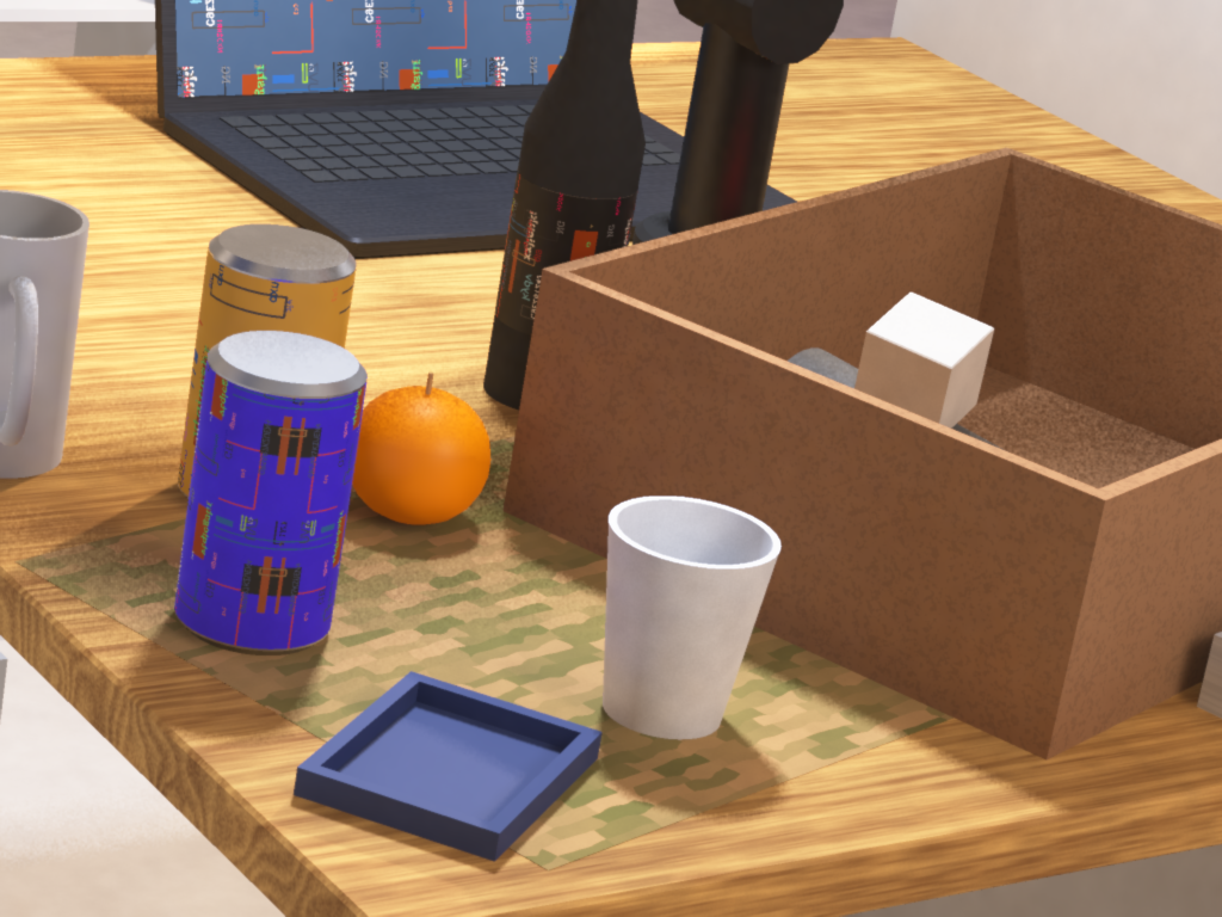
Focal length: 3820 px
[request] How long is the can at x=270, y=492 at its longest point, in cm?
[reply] 13
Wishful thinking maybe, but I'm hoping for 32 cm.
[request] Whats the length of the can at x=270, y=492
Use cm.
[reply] 13
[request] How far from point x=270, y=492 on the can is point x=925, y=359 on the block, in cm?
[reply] 34
